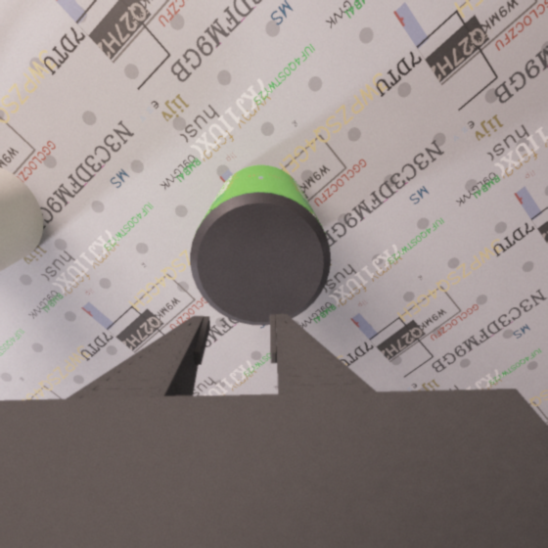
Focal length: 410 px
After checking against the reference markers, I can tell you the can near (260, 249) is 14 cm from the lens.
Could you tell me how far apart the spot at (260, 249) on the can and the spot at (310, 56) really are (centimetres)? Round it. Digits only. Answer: 12
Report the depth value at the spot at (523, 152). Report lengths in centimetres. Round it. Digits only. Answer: 22
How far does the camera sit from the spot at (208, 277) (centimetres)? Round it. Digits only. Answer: 14
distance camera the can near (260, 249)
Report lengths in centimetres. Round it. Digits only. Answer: 14
